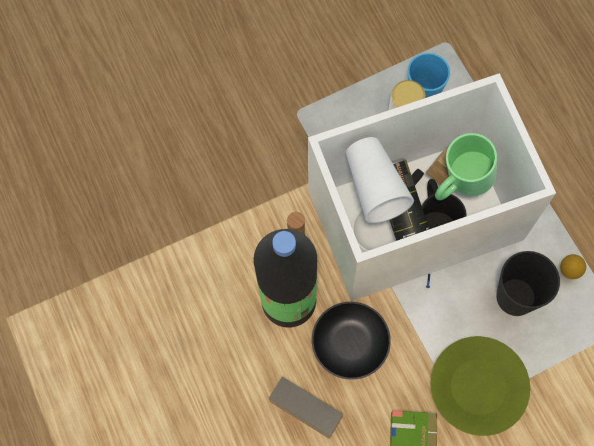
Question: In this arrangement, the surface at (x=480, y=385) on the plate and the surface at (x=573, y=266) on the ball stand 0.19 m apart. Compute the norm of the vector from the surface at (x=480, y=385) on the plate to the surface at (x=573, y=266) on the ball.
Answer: 0.19 m.

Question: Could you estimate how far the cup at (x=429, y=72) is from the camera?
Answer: 1.31 m.

